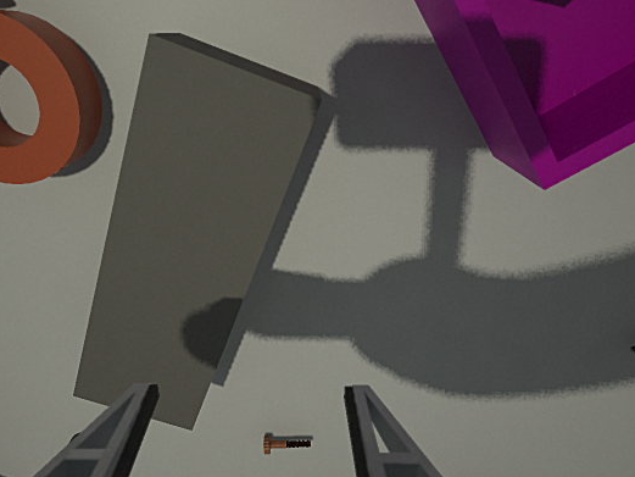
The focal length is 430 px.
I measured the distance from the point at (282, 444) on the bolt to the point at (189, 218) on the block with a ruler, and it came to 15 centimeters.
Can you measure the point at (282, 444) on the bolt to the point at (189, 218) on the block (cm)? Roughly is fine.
15 centimeters.
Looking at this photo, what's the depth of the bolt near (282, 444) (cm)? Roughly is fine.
23 centimeters.
